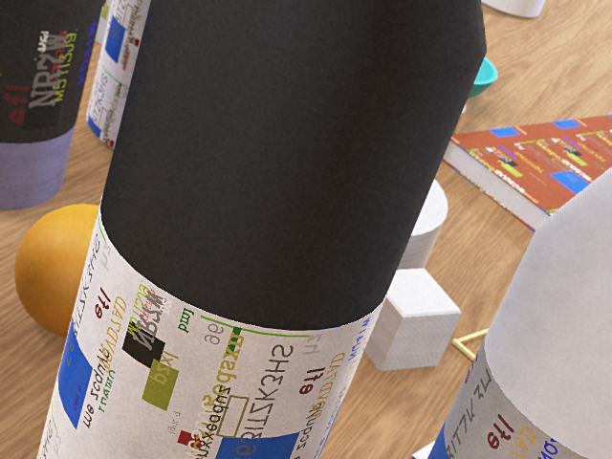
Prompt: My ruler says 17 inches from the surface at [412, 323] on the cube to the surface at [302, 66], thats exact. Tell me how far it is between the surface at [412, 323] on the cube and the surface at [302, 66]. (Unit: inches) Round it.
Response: 17 inches

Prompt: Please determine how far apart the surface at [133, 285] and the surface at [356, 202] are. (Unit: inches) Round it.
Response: 4 inches

